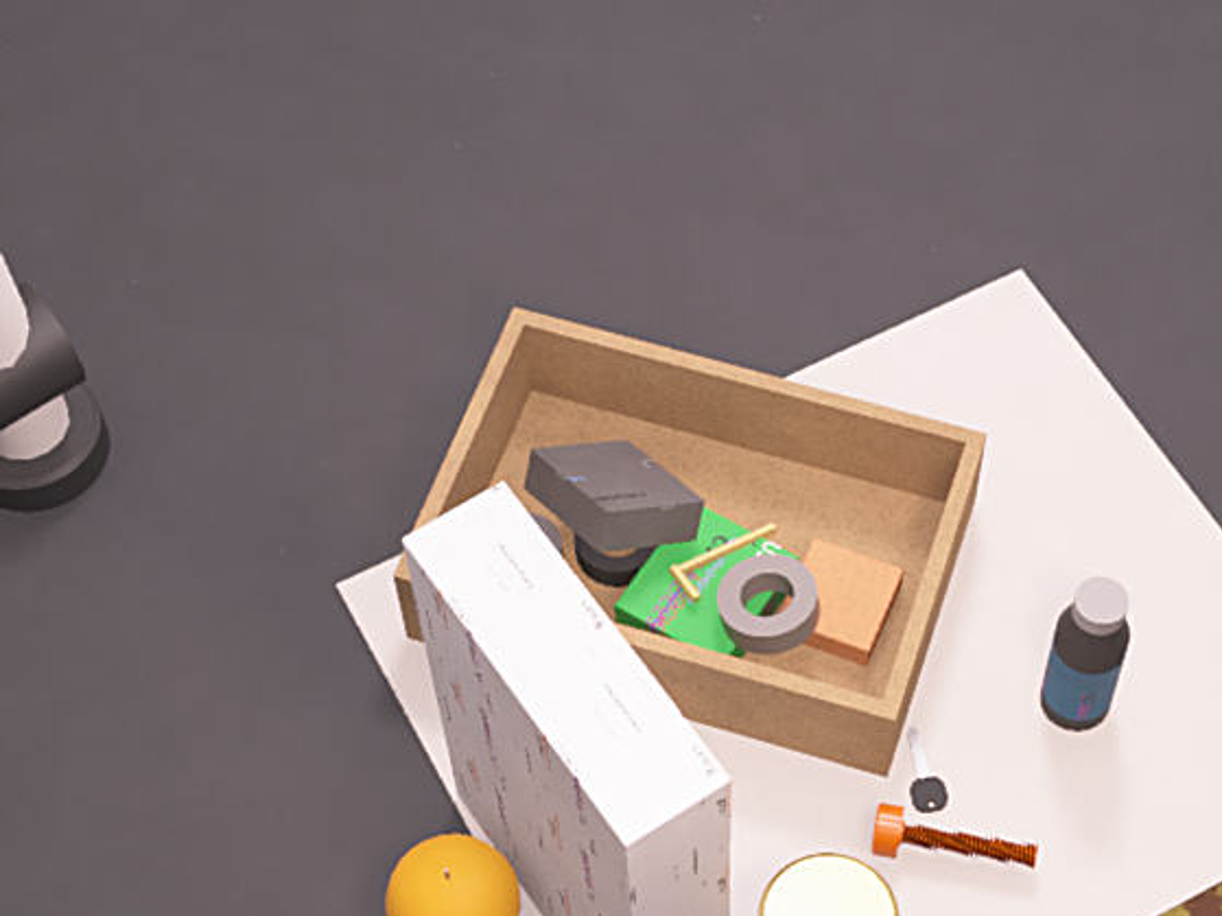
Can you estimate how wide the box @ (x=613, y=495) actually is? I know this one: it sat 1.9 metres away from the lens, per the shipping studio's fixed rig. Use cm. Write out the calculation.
Distance ≈ 190.0 cm, as given
Edges: (540, 502), (690, 489)
Size in the image = √((690 - 540)² + (502 - 489)²) = 151 px
Focal length ≈ 2470 px
True size = distance × size in the image / focal length = 190.0 × 151 / 2470 = 11.6 cm
